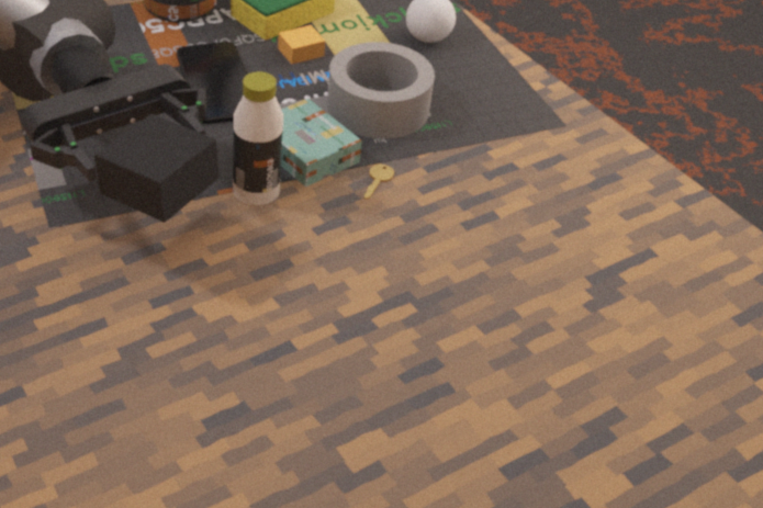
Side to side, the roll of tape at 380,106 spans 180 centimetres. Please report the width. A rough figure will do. It looks closer to 10 centimetres, so I'd double-check that 180 centimetres.
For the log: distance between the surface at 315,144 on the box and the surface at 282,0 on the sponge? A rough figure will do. 26 centimetres
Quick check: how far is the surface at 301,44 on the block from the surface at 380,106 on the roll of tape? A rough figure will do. 16 centimetres
